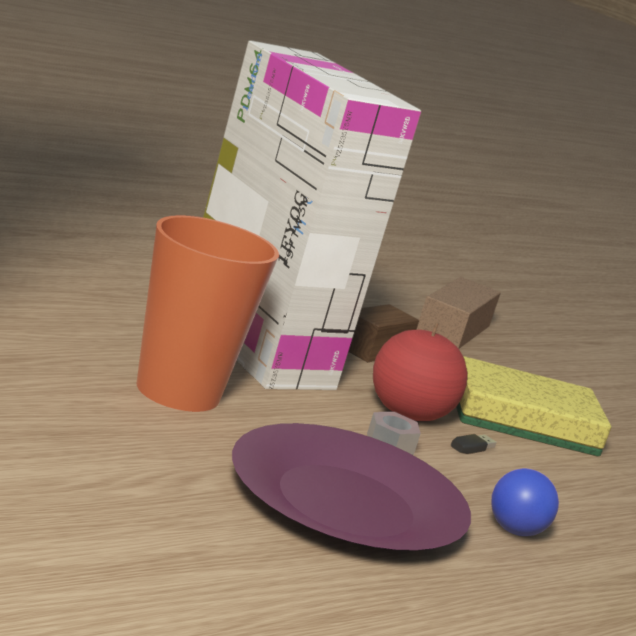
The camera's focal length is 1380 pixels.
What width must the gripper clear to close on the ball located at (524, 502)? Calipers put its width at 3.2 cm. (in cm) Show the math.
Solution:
Actual size = 3.2 cm (as stated)
Answer: 3.2 cm
